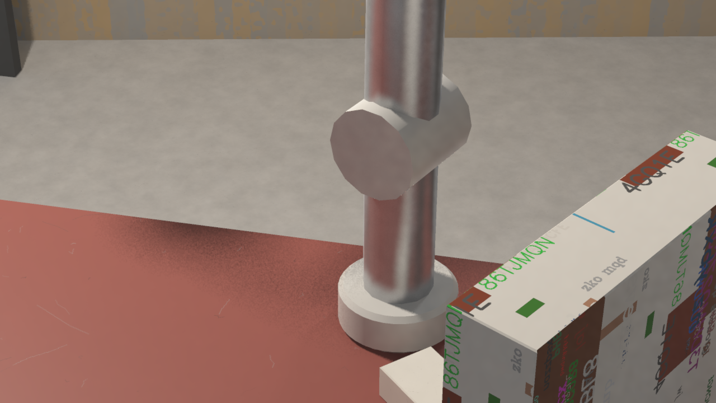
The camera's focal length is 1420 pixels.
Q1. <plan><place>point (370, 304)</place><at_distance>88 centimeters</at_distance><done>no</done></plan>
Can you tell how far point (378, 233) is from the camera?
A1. 104.3 centimeters

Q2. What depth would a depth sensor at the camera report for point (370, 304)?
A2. 107.1 centimeters

